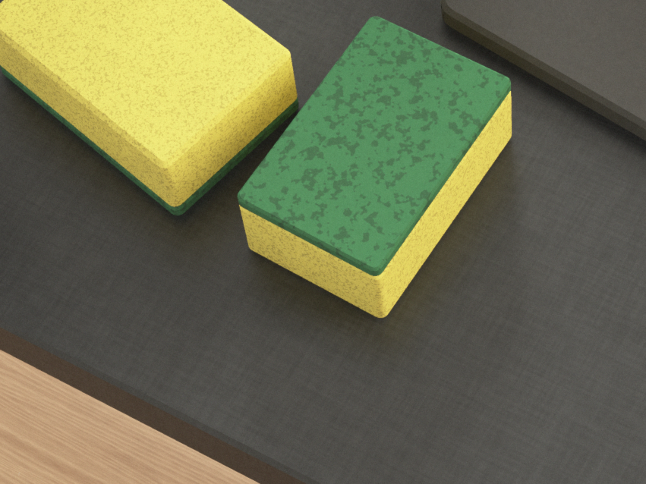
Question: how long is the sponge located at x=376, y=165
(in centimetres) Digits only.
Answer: 10.6

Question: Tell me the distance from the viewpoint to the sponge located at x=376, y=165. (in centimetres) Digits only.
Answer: 80.5

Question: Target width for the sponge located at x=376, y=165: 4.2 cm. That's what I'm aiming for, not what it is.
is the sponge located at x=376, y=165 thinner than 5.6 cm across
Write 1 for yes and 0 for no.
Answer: 0

